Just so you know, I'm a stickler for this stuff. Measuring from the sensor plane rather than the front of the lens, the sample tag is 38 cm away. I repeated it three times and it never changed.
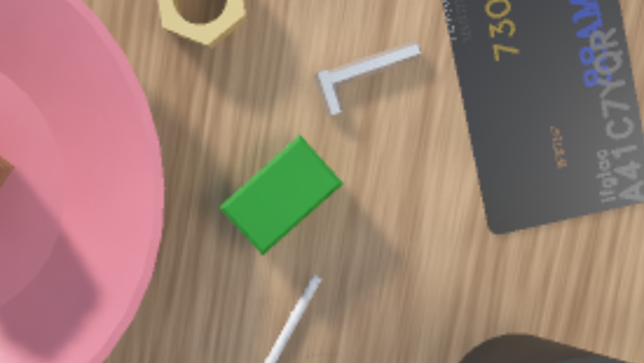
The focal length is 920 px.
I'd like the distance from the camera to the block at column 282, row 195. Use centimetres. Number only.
29
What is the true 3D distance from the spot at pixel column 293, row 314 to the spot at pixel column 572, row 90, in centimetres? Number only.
11
